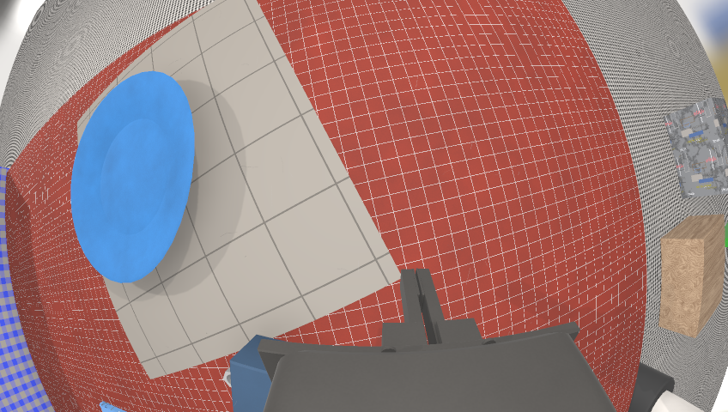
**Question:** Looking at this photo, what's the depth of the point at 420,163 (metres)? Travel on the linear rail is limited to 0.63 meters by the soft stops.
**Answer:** Approx. 0.191 meters.

